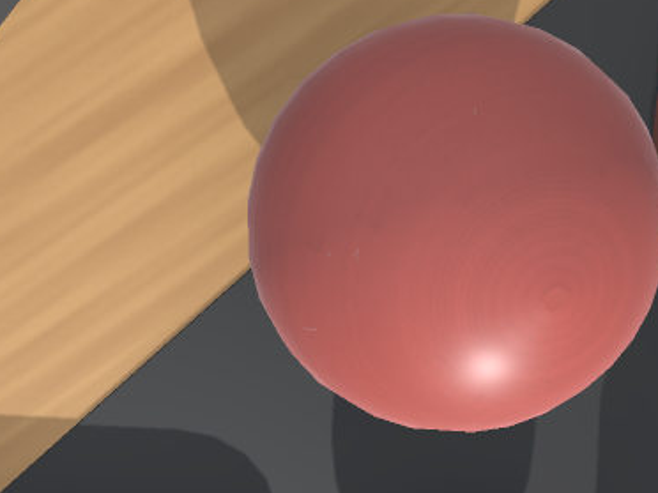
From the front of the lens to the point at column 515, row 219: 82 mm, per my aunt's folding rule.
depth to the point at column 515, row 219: 82 mm
